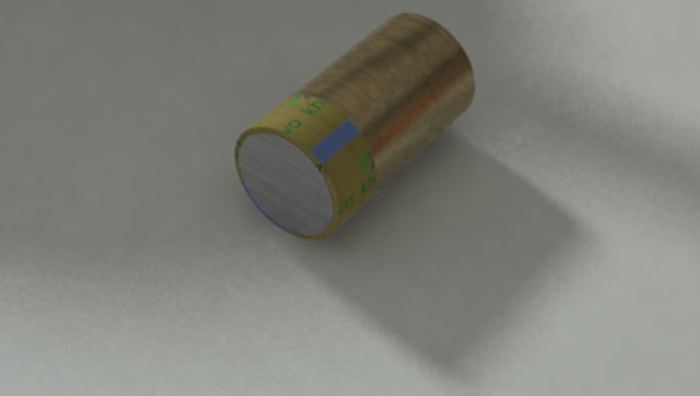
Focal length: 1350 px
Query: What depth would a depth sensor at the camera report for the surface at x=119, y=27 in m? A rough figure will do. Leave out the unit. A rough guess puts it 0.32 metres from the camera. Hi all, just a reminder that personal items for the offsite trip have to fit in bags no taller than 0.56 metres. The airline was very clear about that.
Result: 0.4
